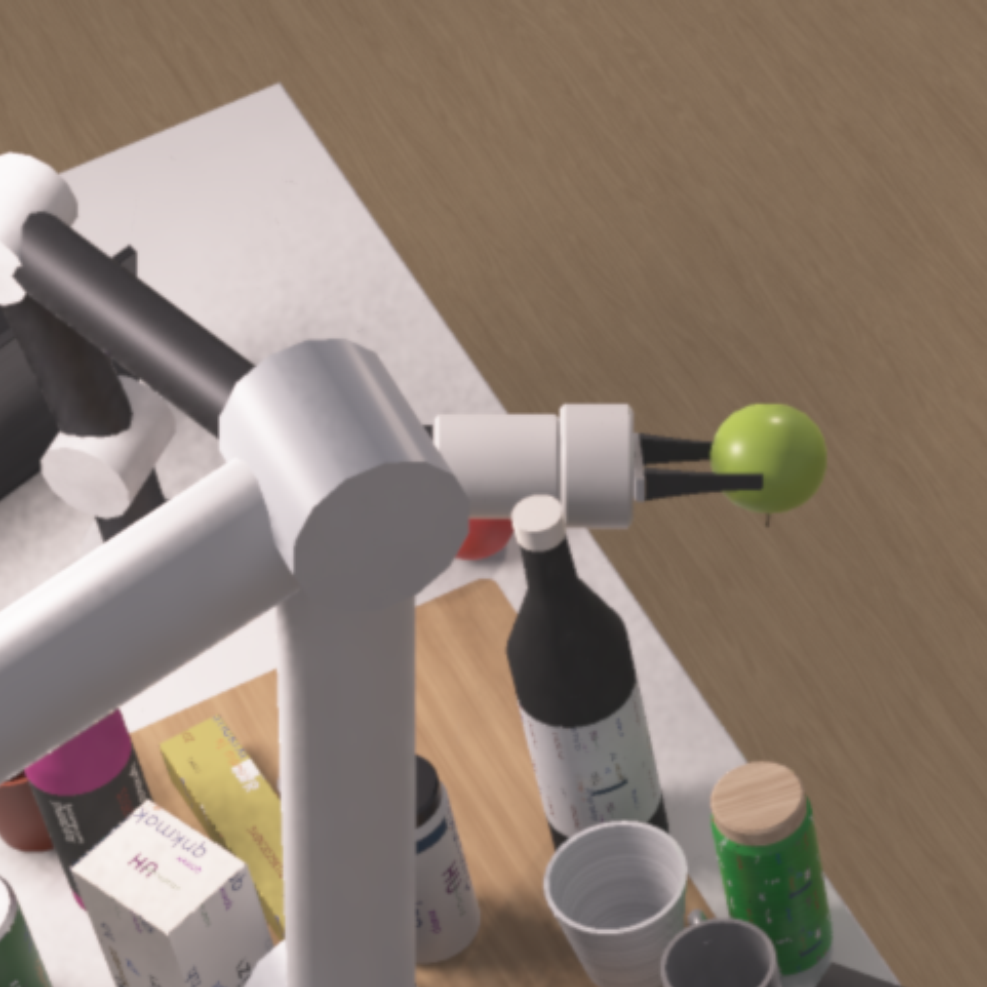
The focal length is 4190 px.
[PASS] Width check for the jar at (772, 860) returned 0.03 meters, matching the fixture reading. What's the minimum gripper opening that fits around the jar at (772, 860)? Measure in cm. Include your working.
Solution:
Physical size ≈ 3.0 cm (from the question)
No estimate is needed, so the answer is 3.0 cm.
